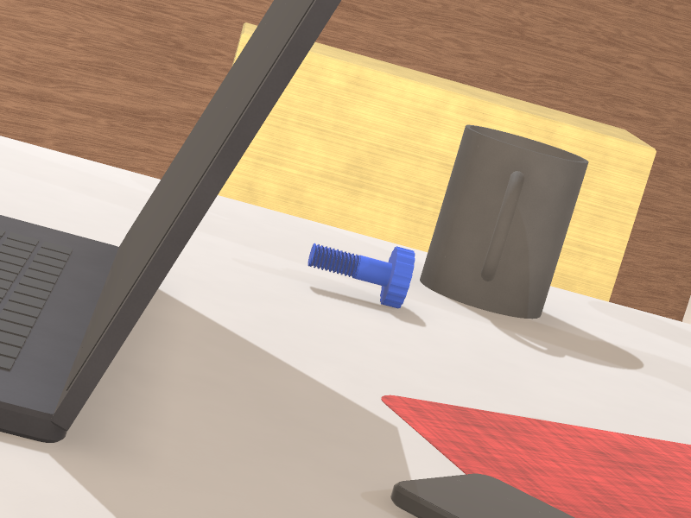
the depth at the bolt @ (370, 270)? 1160 millimetres.
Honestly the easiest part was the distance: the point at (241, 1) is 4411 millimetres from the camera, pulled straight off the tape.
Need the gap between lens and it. 4411 millimetres.
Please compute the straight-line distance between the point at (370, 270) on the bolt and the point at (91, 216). 185 millimetres.
